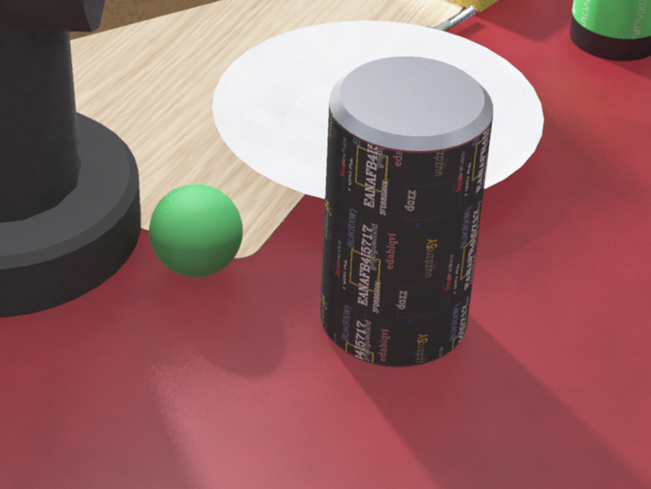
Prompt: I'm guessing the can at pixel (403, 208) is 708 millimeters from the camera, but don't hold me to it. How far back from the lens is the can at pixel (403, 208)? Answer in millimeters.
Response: 594

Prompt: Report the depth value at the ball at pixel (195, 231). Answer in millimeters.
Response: 665

